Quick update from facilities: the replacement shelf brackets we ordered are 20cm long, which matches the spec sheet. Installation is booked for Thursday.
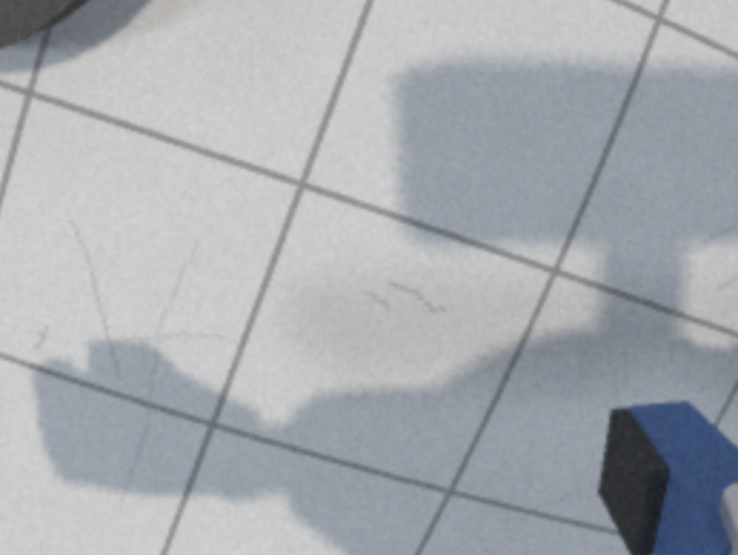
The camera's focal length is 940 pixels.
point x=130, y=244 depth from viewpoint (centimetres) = 15
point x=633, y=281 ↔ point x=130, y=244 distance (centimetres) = 9
